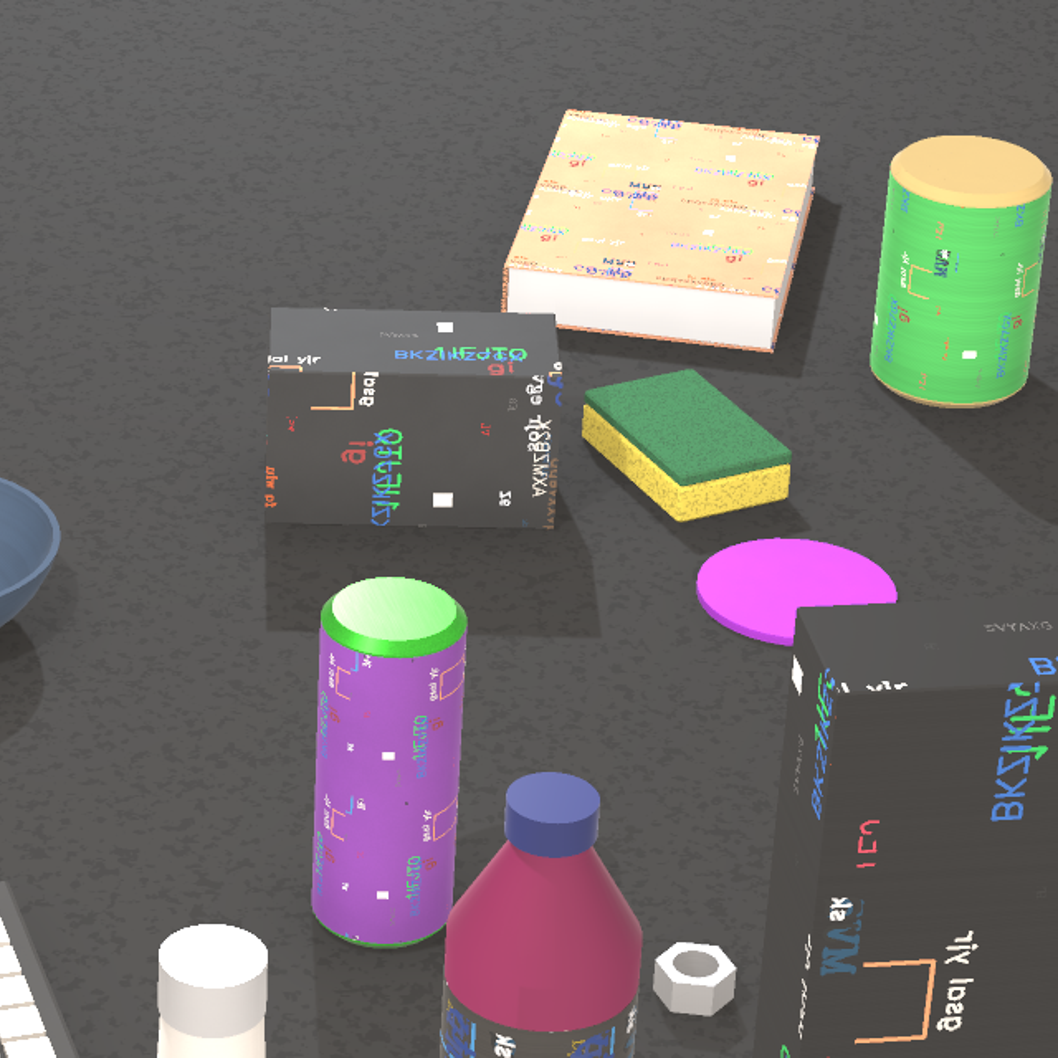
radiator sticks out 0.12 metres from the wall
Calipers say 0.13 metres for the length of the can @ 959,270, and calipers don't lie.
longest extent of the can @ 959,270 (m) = 0.13
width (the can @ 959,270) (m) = 0.08
